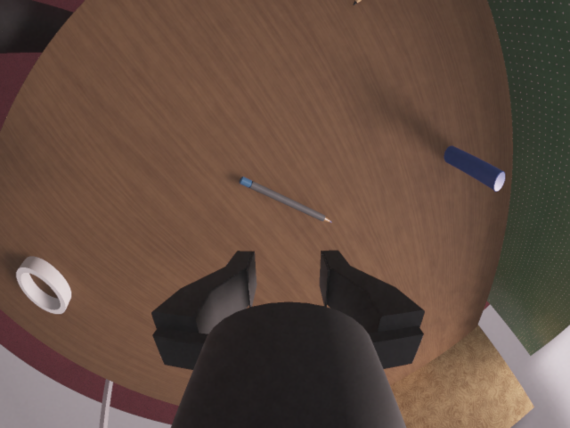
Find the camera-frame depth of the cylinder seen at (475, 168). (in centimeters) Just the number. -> 20.5
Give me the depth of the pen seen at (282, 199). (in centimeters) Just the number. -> 22.9
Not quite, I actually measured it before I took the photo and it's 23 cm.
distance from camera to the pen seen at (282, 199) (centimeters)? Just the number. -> 23
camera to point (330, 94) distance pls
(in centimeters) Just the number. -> 19.4
